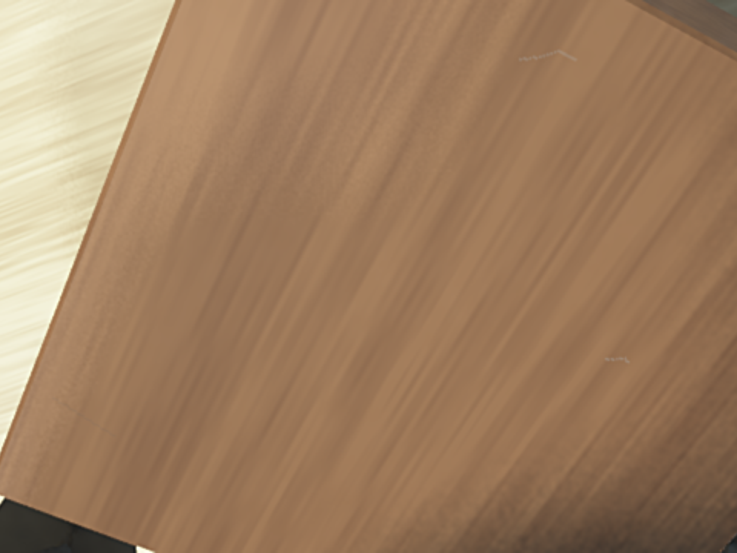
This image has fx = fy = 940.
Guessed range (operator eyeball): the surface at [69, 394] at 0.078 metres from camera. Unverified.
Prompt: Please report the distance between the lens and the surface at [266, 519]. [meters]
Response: 0.08 metres

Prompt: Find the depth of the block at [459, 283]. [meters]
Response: 0.069 metres

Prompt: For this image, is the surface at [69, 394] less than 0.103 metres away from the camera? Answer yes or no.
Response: yes

